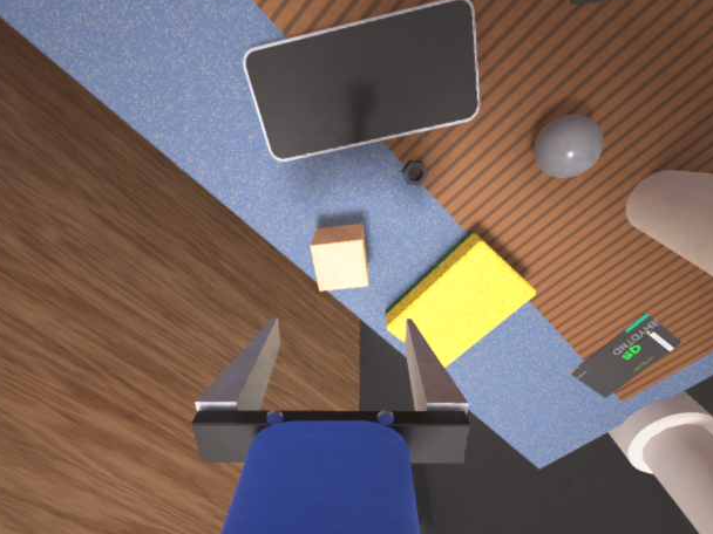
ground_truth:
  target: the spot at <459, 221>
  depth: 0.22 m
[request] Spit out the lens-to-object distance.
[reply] 0.22 m
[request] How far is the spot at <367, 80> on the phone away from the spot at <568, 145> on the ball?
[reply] 0.107 m
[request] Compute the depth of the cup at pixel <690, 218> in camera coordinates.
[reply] 0.167 m
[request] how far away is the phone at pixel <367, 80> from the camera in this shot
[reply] 0.181 m
